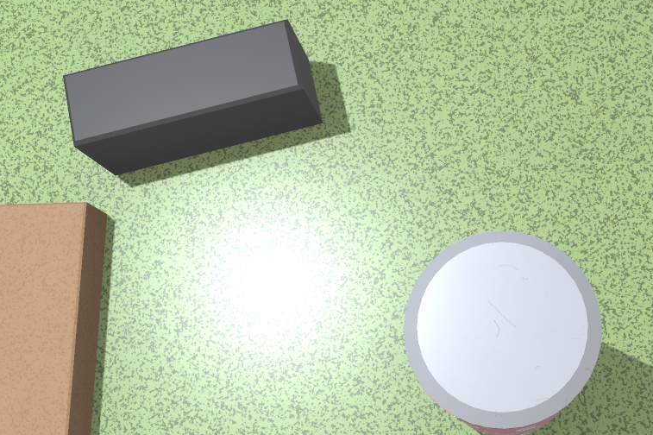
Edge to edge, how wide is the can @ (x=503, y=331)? The width of the can @ (x=503, y=331) is 52mm.
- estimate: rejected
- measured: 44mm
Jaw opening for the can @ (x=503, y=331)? The width across the can @ (x=503, y=331) works out to 44mm.
